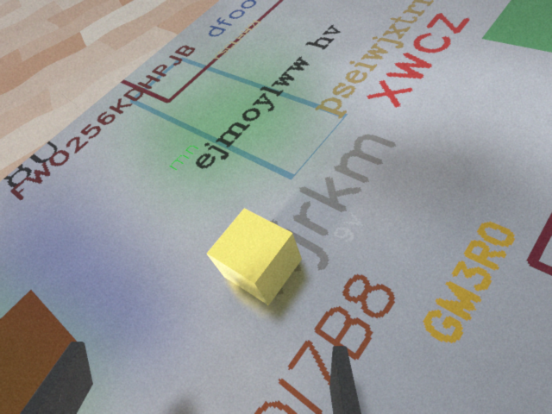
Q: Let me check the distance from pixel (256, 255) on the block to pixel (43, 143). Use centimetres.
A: 18.7 cm.
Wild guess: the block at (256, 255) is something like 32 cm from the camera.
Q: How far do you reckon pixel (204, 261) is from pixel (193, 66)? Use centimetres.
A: 14.8 cm.
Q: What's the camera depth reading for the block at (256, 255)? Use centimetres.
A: 14.8 cm.
